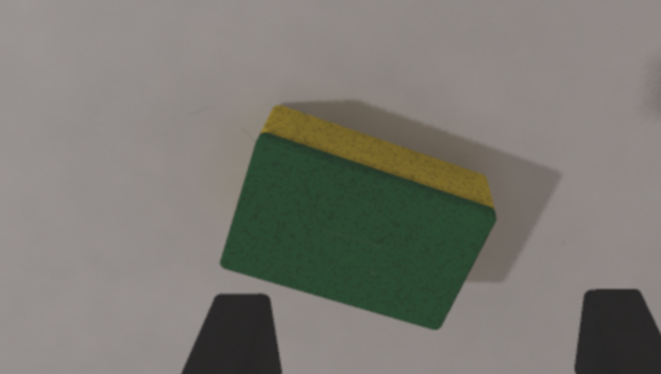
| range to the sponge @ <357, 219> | 224 millimetres |
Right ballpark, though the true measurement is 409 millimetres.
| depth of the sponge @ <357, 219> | 409 millimetres |
